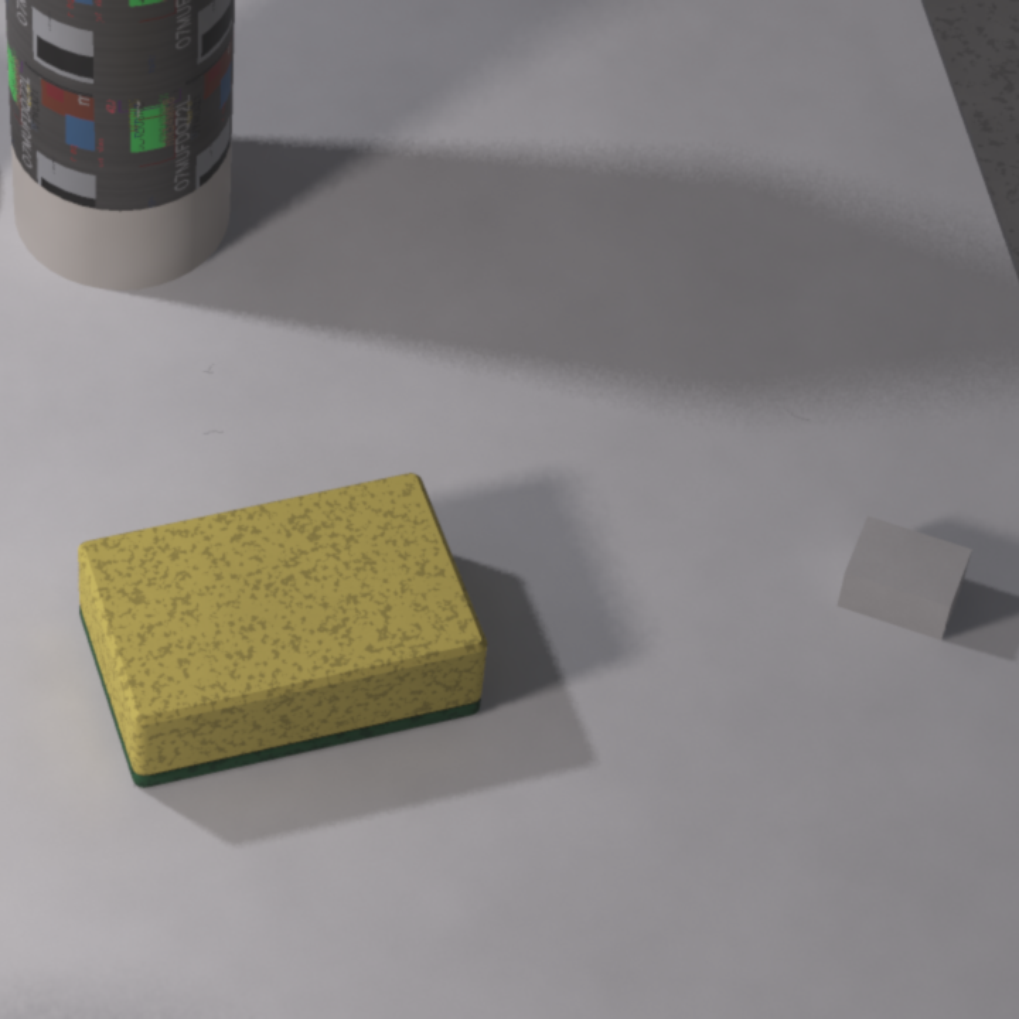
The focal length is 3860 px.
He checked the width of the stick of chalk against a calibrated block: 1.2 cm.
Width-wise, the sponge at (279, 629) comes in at 8 cm.
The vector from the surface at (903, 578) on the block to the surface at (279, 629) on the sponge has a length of 20.5 cm.
